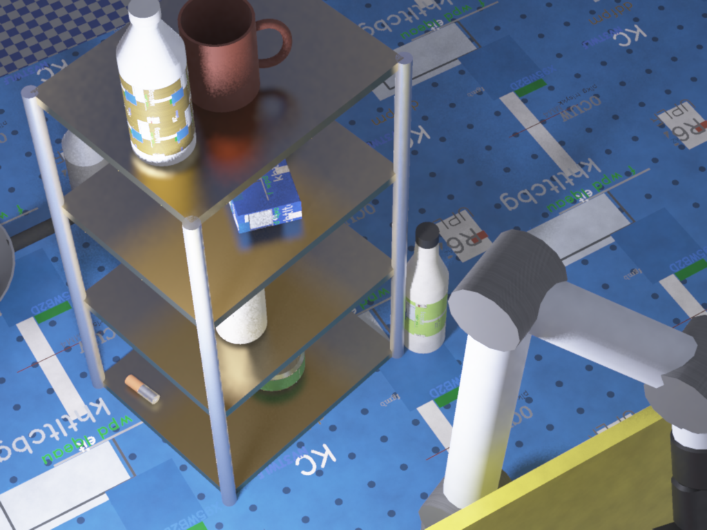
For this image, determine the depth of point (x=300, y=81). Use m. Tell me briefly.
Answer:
That's 1.81 m.
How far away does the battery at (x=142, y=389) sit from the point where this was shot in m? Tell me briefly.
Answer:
It's roughly 2.23 m from the lens.
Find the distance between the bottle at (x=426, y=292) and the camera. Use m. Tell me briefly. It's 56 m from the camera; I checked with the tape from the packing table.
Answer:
It looks closer to 2.18 m, so I'd double-check that 56 m.
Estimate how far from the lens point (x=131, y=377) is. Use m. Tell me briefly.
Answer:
I'd estimate 2.24 m.
